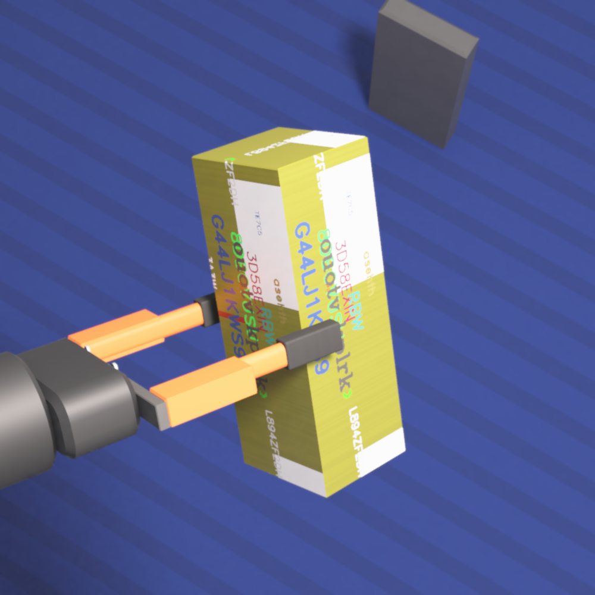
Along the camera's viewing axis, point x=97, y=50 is 179 cm out.
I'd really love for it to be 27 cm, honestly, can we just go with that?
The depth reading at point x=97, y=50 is 179 cm.
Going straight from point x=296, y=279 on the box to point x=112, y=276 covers 107.1 cm.
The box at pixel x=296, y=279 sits 64.1 cm from the camera.
